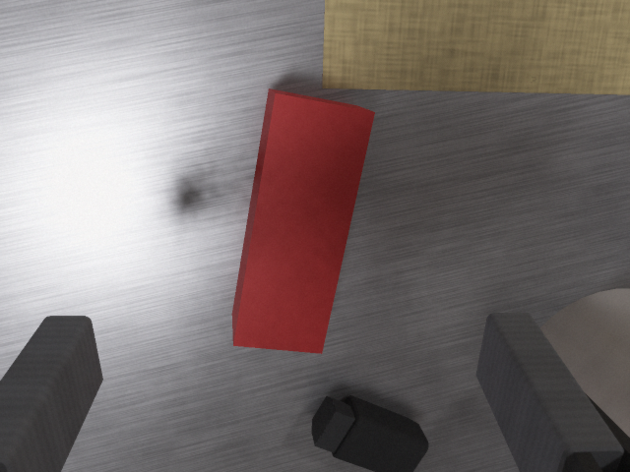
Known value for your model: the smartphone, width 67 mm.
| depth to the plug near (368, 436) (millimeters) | 210 |
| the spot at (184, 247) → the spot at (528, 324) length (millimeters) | 121 |
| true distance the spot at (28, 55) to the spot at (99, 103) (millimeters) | 24 |
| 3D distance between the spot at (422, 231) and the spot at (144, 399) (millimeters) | 126 |
